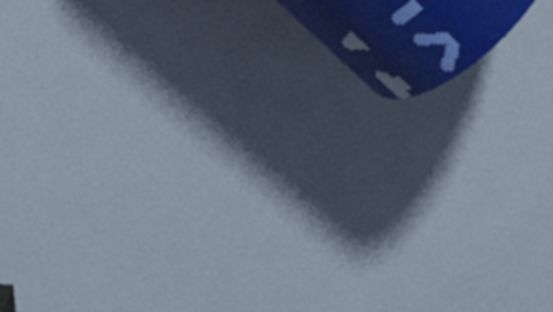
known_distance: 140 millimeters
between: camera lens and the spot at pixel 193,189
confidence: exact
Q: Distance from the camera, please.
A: 140 millimeters
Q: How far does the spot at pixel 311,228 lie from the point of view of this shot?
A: 144 millimeters
